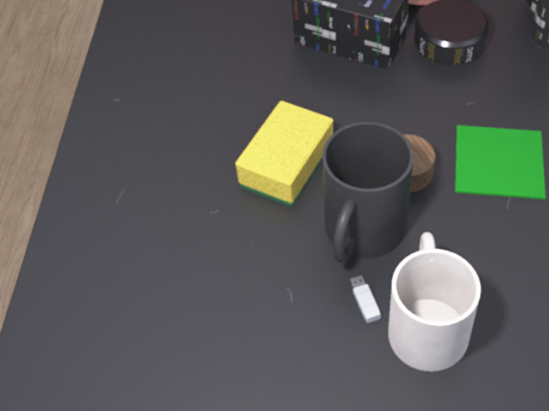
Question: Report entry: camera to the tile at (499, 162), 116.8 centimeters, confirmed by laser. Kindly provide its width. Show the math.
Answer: Depth ≈ 116.8 cm, as given
Edge pixels: (456, 159), (542, 165)
Apparent size = √((542 − 456)² + (165 − 159)²) = 86 px
Focal length ≈ 830 px
Physical size = depth × apparent size / focal length = 116.8 × 86 / 830 = 12.1 cm
